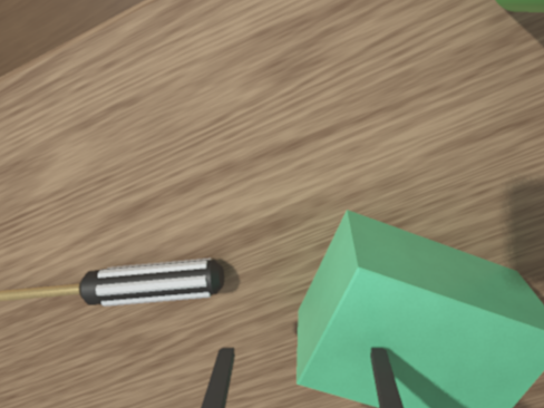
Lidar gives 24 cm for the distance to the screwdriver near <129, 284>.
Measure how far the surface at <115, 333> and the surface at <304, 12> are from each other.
about 22.1 cm
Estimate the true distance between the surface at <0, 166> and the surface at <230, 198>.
about 12 cm
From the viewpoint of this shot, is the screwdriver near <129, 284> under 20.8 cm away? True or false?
false
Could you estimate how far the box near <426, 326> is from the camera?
about 19 cm
